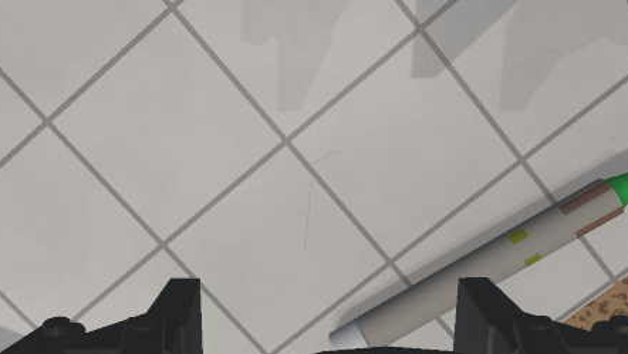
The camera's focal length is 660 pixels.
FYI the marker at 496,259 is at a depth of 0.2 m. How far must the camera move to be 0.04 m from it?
0.16 m
